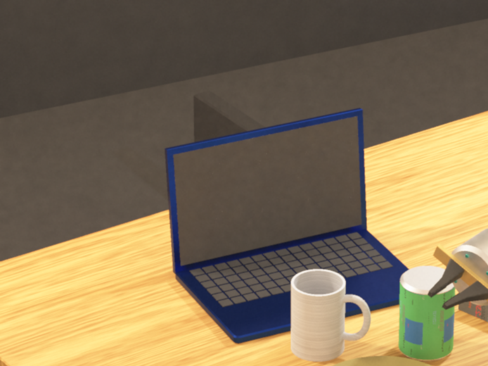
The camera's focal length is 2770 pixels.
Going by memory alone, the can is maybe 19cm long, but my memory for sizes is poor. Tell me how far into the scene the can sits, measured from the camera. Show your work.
Real size ~ 12.7 cm
Edge pixels: (425, 361), (428, 266)
Apparent size = sqrt((428 - 425)**2 + (361 - 266)**2) = 95 px
Distance from the camera = focal length * real size / apparent size = 2770 * 12.7 / 95 = 370.3 cm
